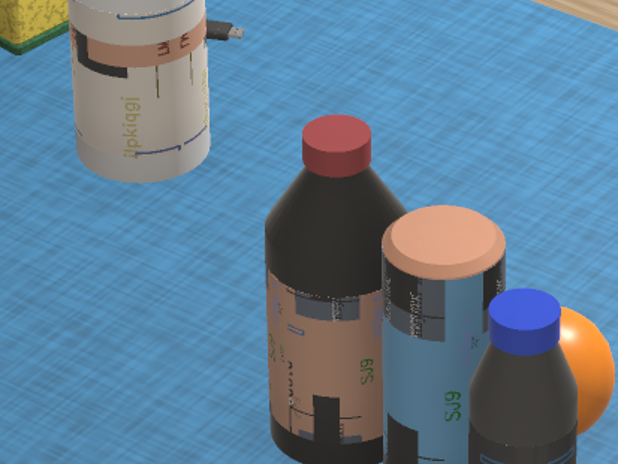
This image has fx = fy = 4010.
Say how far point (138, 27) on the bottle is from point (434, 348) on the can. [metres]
0.3 meters
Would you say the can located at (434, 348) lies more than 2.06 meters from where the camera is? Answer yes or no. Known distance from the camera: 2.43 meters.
yes
